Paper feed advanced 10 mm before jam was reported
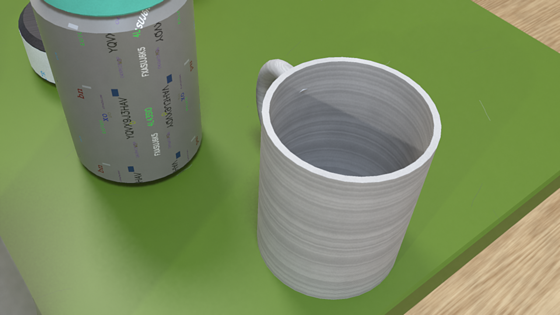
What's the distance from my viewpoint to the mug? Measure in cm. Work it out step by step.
Real size ≈ 11.8 cm
Edge pixels: (348, 57), (349, 297)
Apparent size = √((349 − 348)² + (297 − 57)²) = 240 px
Focal length ≈ 590 px
Distance from the camera = focal length × real size ÷ apparent size = 590 × 11.8 ÷ 240 = 29.0 cm
